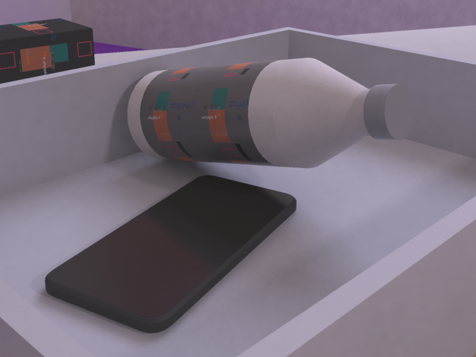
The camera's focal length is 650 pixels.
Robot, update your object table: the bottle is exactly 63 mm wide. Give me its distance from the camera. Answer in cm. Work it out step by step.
Real size ≈ 6.3 cm (your figure)
Edges: (271, 61), (271, 165)
Apparent size = 165 - 61 = 104 px
Depth = focal length × real size / apparent size = 650 × 6.3 / 104 = 39.4 cm
